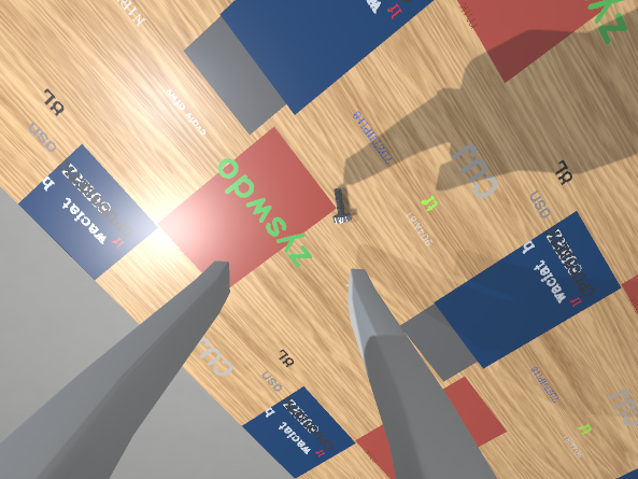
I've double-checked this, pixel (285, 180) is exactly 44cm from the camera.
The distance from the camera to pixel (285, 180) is 44cm.
